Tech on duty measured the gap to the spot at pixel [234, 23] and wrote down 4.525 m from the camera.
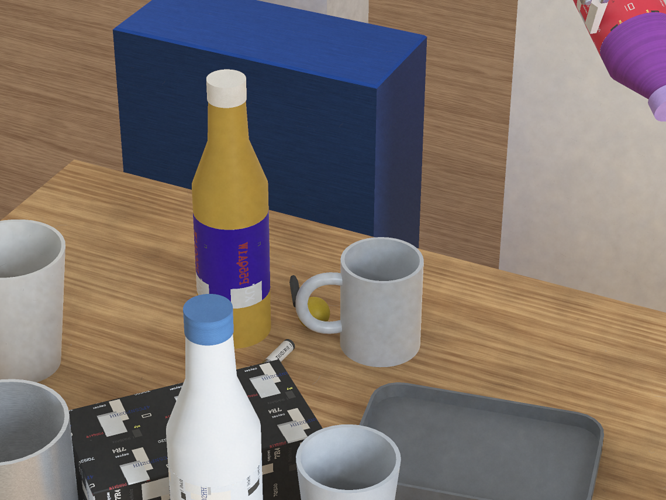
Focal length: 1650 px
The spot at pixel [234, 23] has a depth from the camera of 4.525 m.
